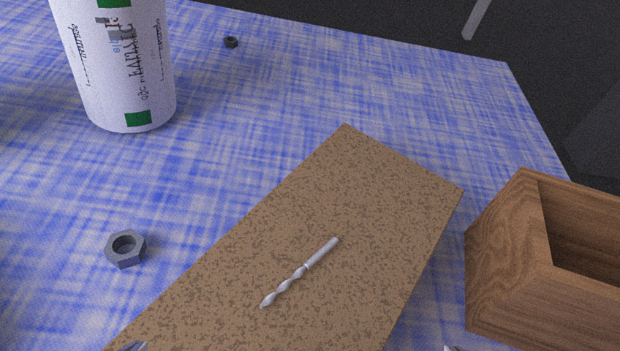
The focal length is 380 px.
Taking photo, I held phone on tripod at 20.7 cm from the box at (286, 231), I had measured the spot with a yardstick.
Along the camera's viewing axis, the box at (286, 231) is 20.7 cm out.
